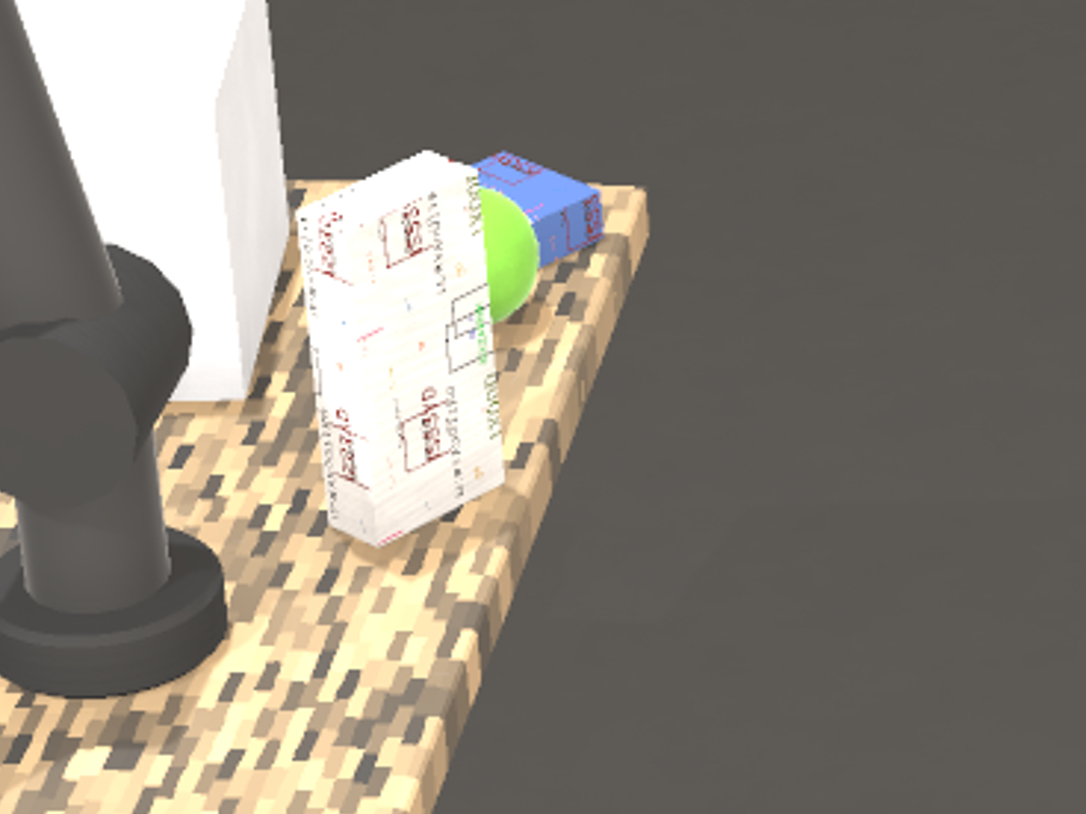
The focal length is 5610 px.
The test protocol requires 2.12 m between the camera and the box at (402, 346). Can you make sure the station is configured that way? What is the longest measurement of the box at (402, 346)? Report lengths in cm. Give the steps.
Distance ~ 277.7 cm
Edges: (385, 173), (420, 522)
Size in the image = sqrt((420 - 385)**2 + (522 - 173)**2) = 351 px
True size = distance * size in the image / focal length = 277.7 * 351 / 5610 = 17.4 cm
